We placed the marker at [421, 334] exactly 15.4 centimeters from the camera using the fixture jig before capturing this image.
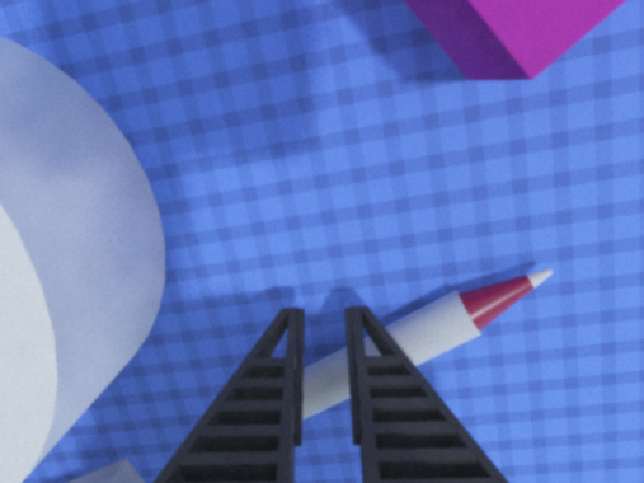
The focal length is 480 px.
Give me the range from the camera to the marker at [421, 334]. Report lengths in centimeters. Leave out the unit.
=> 15.4
